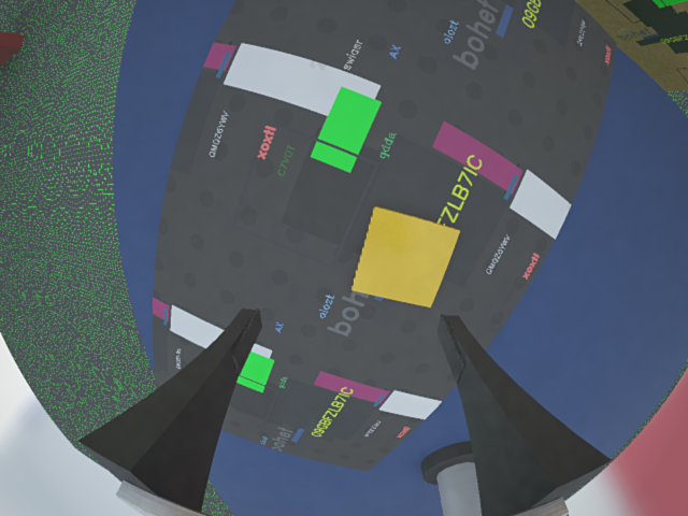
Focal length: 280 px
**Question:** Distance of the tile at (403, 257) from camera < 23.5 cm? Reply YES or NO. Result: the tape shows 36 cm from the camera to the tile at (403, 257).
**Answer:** NO

